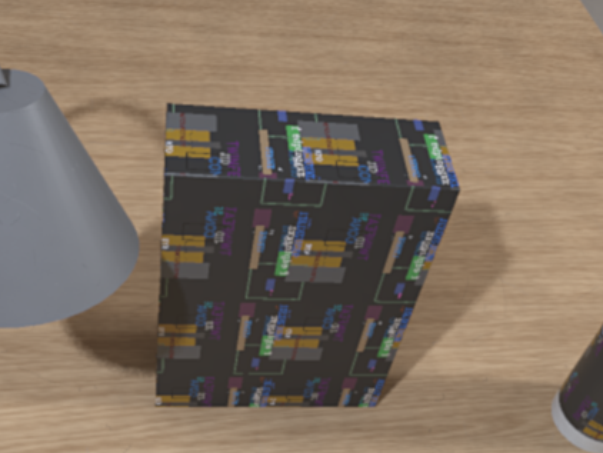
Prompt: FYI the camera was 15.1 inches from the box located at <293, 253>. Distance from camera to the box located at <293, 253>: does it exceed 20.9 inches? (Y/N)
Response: N

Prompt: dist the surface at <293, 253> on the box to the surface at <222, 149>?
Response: 2.4 inches

